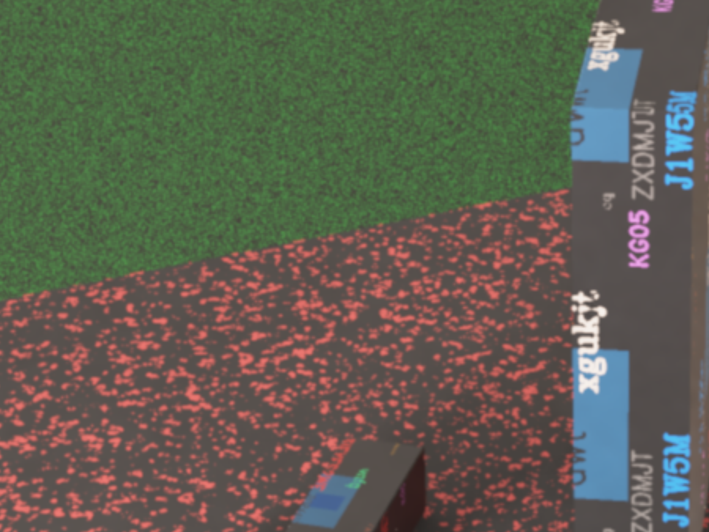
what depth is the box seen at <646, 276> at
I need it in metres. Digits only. 1.68
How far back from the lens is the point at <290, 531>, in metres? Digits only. 1.79
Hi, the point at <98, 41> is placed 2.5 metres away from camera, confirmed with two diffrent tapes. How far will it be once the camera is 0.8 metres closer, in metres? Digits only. 1.7
